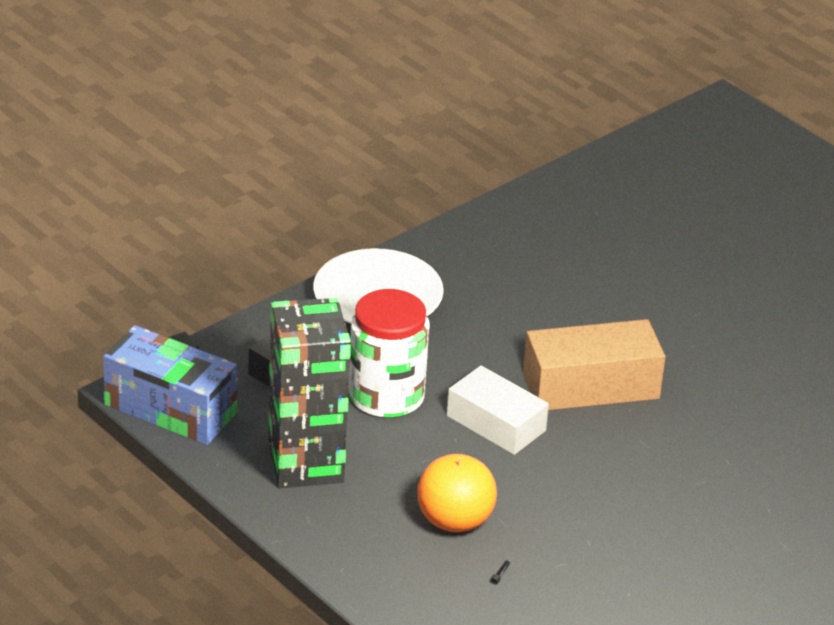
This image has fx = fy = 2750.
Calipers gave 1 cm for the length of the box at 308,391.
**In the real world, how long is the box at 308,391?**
1 cm can't be right. It looks like about 21 cm.

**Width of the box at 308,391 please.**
Probably around 8 cm.

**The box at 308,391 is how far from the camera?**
Looks like 285 cm.

